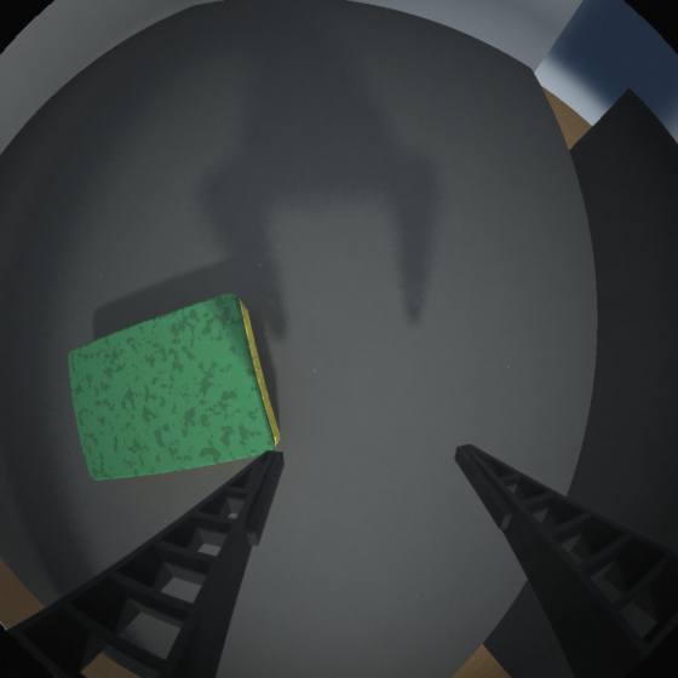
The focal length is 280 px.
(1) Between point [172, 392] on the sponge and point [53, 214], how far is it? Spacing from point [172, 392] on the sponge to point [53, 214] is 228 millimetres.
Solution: I'll go with the given 228 millimetres.
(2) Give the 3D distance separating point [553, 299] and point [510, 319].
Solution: 53 millimetres
